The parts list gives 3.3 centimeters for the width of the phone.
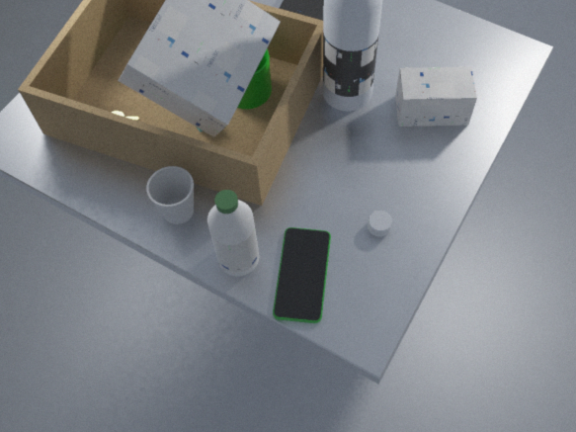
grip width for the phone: 3.3 centimeters.
